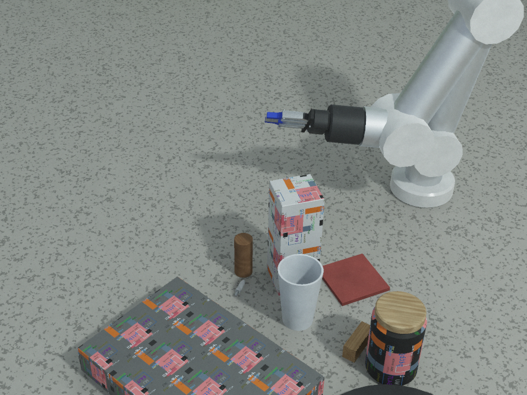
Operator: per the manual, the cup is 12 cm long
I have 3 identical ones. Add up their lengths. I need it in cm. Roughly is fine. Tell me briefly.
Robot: That comes to 36 cm.
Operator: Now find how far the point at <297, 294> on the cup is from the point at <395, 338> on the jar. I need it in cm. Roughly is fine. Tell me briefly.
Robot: I get 17 cm.
